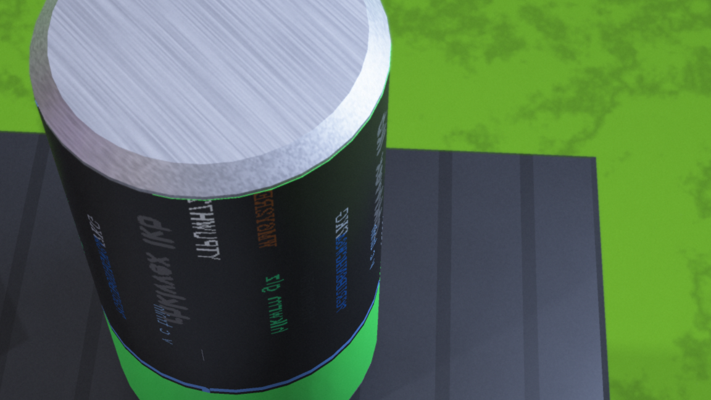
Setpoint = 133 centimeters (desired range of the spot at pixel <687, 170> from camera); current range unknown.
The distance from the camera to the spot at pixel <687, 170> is 114 centimeters.
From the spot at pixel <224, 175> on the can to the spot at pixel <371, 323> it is 10 centimeters.
